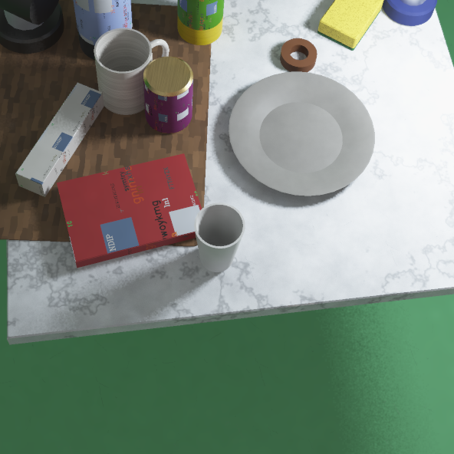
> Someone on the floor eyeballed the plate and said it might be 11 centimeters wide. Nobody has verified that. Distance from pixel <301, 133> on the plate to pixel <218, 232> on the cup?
About 23 centimeters.
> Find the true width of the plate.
About 23 centimeters.
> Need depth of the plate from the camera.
About 144 centimeters.
